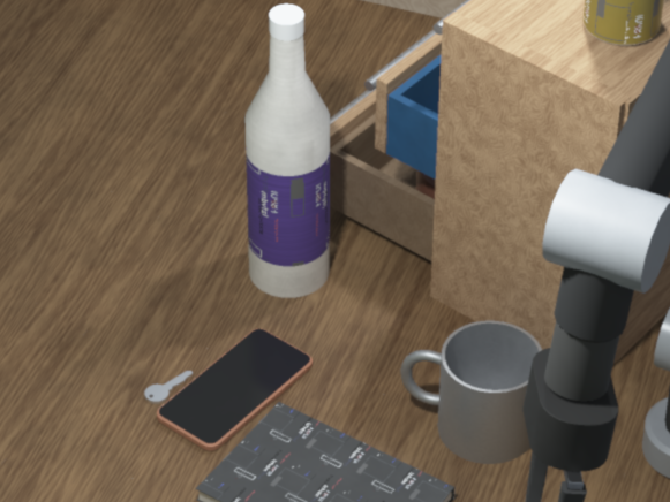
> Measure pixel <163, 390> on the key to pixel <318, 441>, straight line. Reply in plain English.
Approximately 0.16 meters.
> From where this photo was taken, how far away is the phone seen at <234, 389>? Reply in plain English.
It's roughly 2.15 meters from the lens.
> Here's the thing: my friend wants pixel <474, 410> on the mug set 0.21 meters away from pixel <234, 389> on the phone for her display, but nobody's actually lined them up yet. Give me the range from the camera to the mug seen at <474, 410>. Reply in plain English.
The mug seen at <474, 410> sits about 2.05 meters away.
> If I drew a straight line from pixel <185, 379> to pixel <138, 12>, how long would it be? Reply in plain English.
About 0.56 meters apart.
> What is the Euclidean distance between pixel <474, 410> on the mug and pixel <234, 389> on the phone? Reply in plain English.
Close to 0.23 meters.
